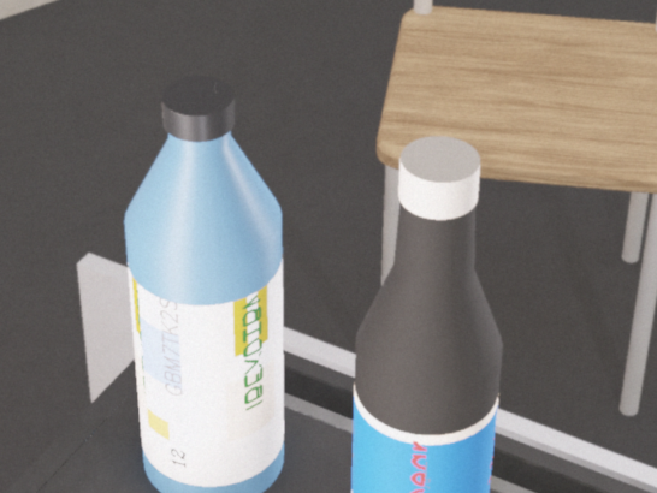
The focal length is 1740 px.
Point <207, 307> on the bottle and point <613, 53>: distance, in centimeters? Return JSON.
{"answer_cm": 200.6}

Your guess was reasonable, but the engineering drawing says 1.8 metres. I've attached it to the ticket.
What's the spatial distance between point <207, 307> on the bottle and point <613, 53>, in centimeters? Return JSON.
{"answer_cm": 180}

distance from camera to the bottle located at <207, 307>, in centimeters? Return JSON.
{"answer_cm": 66.9}

